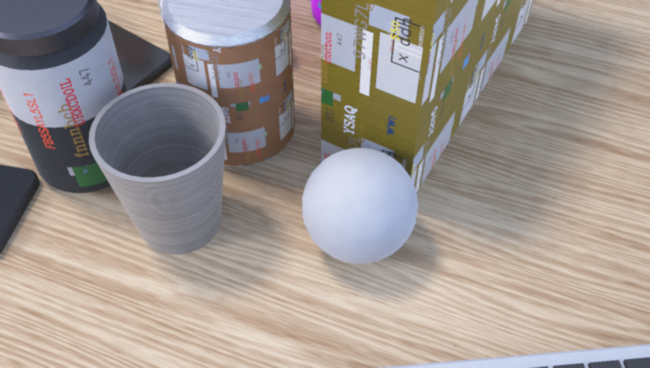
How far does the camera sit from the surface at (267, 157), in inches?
It's 19.1 inches away.

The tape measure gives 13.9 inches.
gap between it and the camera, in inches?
13.9 inches, as you mentioned.

